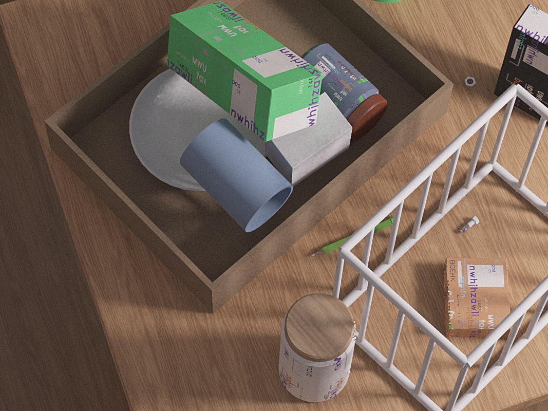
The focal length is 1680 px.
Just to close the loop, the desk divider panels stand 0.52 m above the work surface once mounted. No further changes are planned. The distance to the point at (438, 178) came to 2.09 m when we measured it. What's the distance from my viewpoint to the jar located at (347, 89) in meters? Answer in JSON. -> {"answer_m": 2.05}
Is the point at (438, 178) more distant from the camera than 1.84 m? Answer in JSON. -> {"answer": true}
